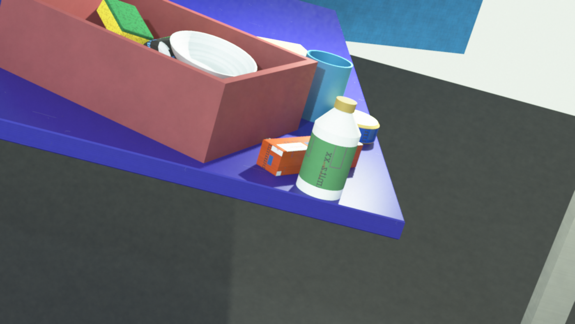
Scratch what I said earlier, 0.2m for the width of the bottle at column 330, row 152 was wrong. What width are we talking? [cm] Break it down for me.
Depth: about 145.2 cm
Endpoints: (309, 140), (354, 154)
Apparent span = sqrt((354 - 309)^2 + (154 - 140)^2) = 47 px
Focal length: about 1040 px
Physical span = depth * apparent span / focal length = 145.2 * 47 / 1040 = 6.6 cm
